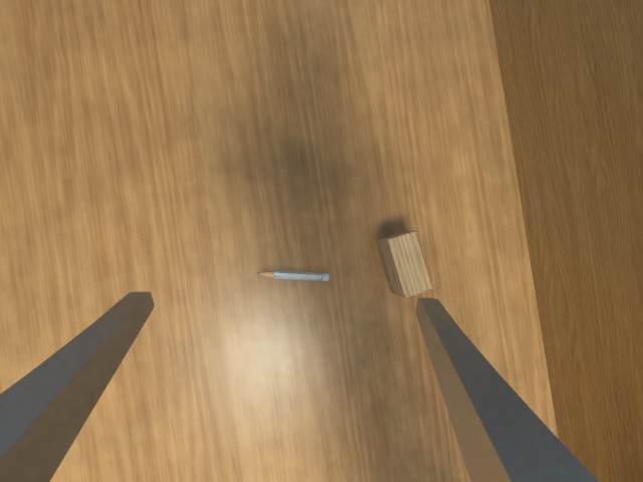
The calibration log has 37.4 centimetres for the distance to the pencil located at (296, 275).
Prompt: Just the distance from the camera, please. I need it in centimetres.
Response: 37.4 centimetres.

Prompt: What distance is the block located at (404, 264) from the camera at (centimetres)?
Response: 34.3 centimetres.

